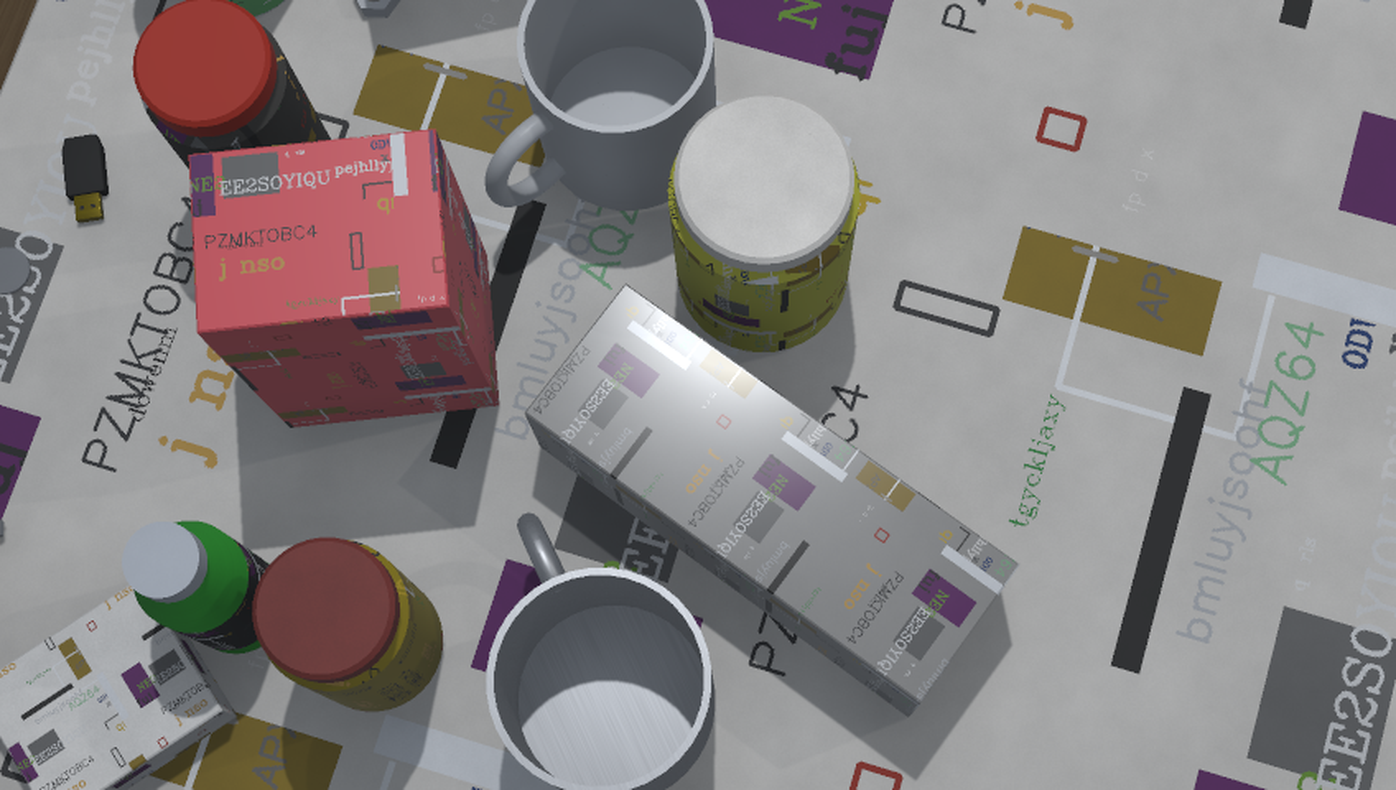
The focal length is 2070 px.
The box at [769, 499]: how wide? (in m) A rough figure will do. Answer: about 0.08 m
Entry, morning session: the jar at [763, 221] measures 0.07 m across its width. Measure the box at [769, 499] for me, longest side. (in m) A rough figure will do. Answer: about 0.19 m
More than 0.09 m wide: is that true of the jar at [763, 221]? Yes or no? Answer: no
